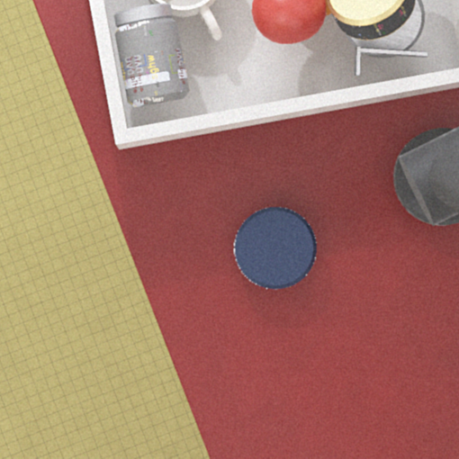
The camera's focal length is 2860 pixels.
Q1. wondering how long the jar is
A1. ~0.3 feet.

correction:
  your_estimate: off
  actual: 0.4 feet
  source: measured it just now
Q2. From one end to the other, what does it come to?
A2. 0.4 feet.

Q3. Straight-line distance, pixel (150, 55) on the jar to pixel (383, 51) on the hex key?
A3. ~1 foot.

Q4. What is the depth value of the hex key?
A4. ~11.9 feet.

